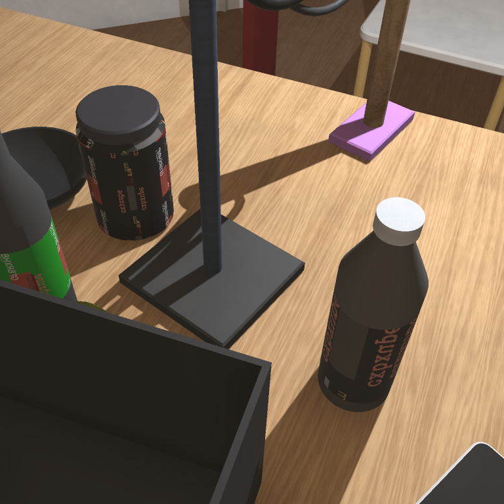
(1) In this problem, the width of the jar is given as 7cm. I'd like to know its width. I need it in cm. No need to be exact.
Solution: 7
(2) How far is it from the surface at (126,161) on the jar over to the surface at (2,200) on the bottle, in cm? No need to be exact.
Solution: 12
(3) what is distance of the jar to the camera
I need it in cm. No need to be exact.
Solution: 49
